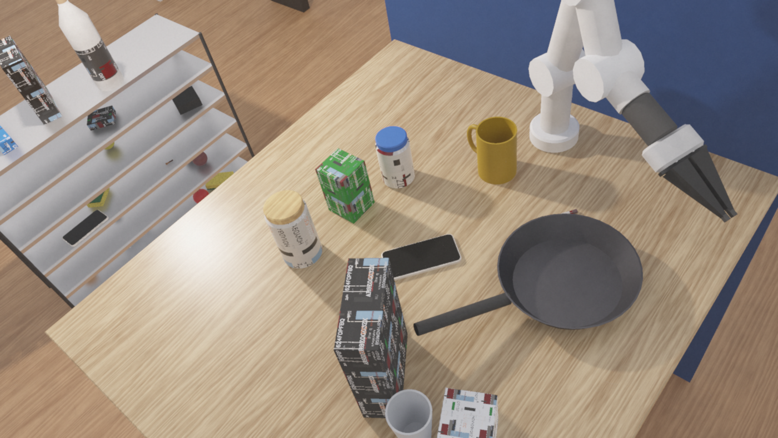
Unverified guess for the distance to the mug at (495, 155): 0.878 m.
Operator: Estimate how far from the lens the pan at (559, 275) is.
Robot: The depth is 1.106 m.
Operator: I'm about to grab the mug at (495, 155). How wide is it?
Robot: 0.084 m wide.
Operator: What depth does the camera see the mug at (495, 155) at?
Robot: 1.209 m from the camera.
